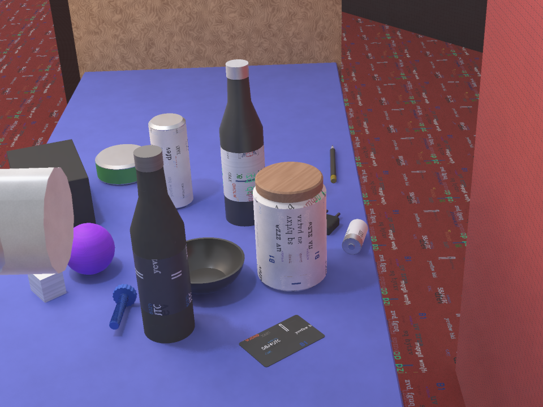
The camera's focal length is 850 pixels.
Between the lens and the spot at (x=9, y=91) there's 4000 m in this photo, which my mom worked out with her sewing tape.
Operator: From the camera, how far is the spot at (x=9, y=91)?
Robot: 4000 m can't be right. It looks like about 4030 millimetres.
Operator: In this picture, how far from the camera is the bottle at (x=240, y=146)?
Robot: ~1132 millimetres
